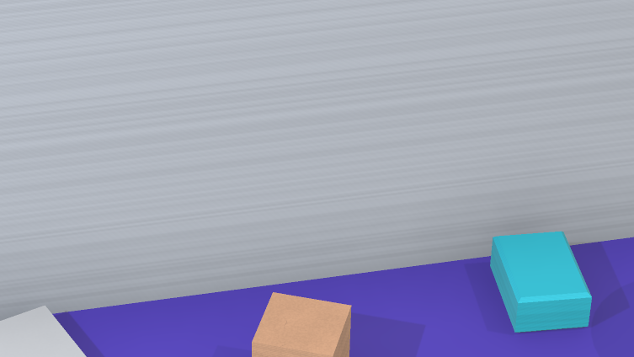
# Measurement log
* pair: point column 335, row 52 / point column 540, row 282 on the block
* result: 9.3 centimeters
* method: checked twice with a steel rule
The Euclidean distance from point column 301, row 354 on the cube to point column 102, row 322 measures 7.3 centimeters.
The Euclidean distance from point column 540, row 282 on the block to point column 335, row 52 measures 9.3 centimeters.
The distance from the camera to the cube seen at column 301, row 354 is 52.2 centimeters.
